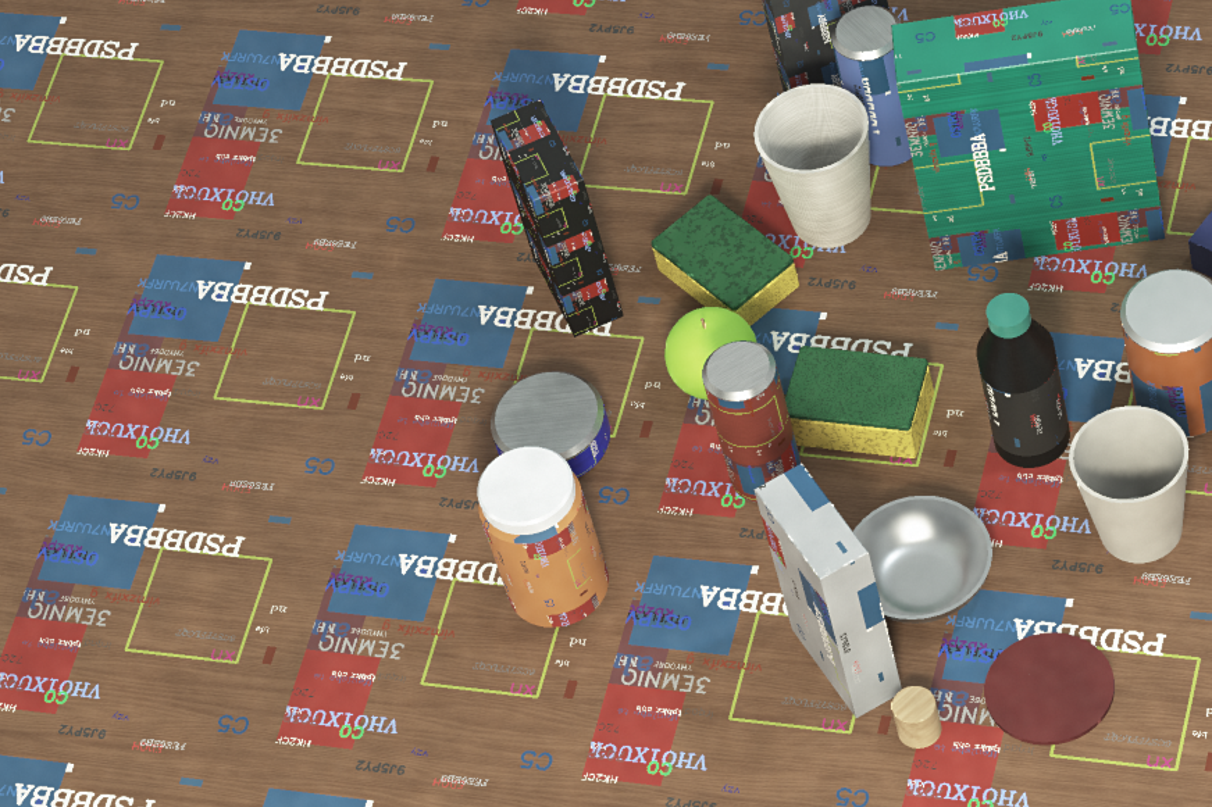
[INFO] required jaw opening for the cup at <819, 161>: 8 centimeters.
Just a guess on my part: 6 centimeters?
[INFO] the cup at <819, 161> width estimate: 8 centimeters.
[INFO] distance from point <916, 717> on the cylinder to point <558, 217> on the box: 47 centimeters.
